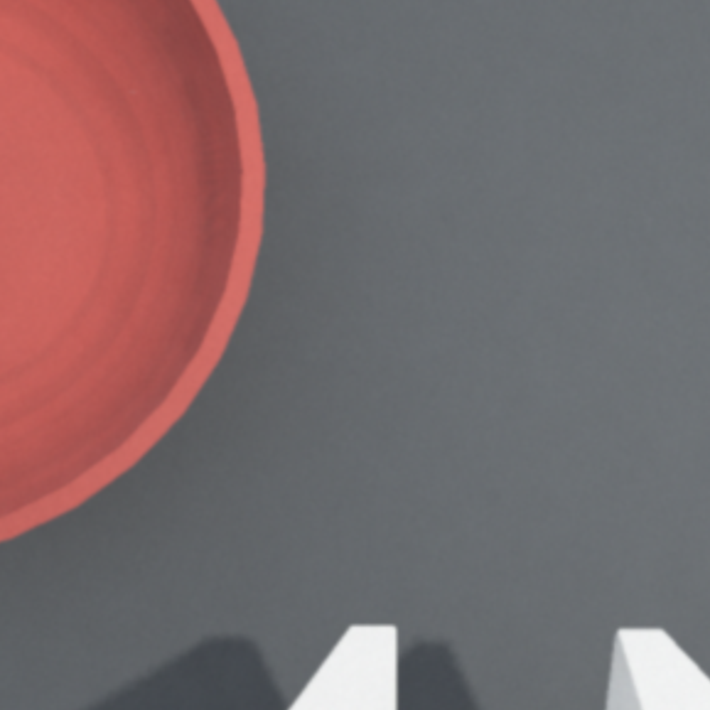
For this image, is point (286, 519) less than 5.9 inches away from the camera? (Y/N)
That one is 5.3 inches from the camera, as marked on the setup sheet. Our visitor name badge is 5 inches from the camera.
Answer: Y.
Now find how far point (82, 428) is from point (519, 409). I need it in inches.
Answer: 2.4 inches.
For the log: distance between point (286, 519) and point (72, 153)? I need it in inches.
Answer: 2.3 inches.
